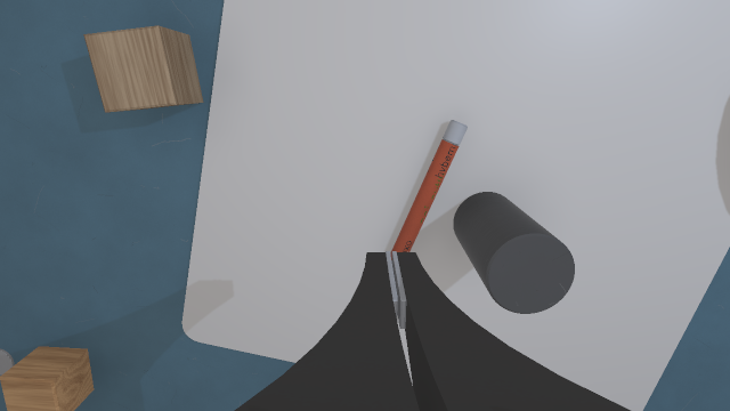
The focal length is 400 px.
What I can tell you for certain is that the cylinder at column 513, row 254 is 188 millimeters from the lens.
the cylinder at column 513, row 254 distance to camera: 188 millimeters.
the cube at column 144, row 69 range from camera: 210 millimeters.
